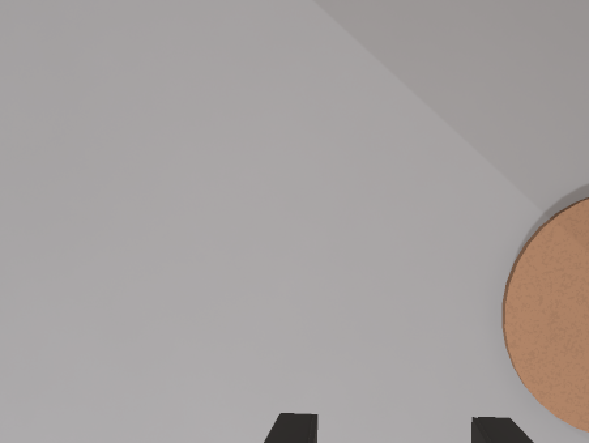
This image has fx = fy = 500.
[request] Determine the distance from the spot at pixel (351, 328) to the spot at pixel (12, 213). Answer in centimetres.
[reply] The spot at pixel (351, 328) and the spot at pixel (12, 213) are 14.8 cm apart.
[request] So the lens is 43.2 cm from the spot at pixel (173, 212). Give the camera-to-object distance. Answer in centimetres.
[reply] In camera coordinates, the spot at pixel (173, 212) has a depth of 43.2 cm.
